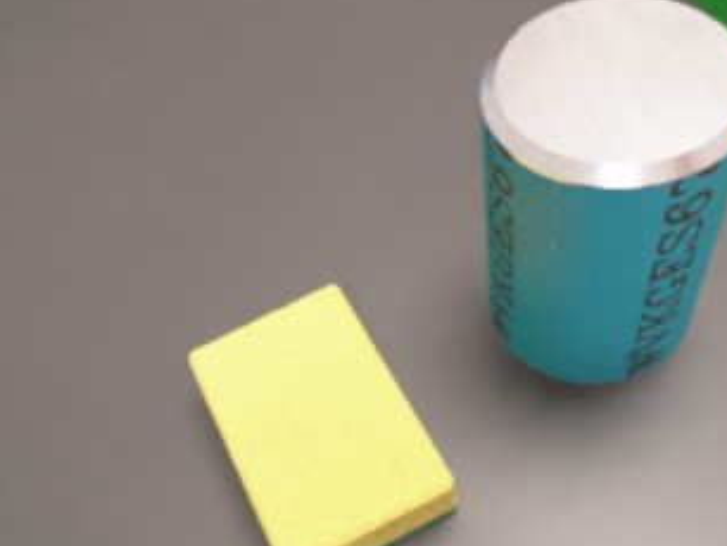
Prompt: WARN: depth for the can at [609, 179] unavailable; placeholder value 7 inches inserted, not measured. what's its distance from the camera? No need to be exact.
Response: Approx. 8 inches.

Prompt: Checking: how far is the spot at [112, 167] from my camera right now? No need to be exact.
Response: Approx. 16 inches.

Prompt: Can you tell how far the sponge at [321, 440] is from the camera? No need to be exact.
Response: Approx. 11 inches.

